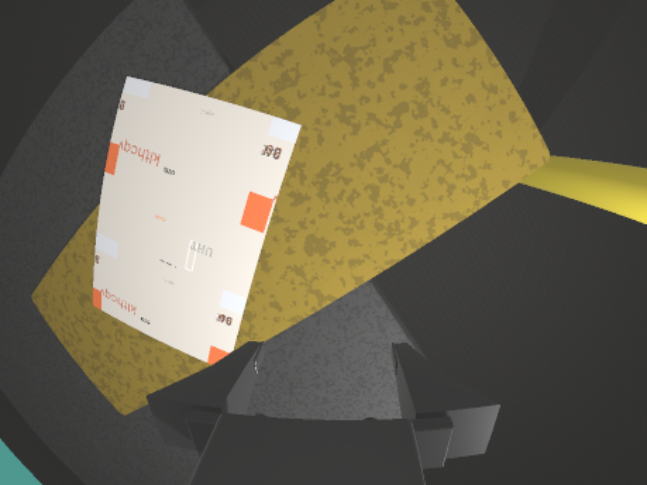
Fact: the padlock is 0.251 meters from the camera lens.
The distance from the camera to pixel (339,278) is 0.347 meters.
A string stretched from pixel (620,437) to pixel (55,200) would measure 2.764 meters.
